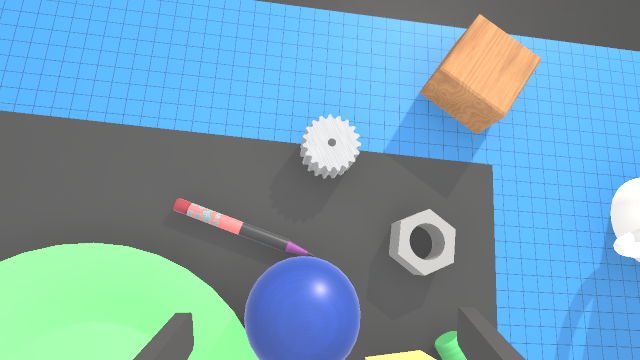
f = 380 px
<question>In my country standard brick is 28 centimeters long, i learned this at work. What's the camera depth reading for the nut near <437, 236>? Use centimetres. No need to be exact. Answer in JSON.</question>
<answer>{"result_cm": 26}</answer>
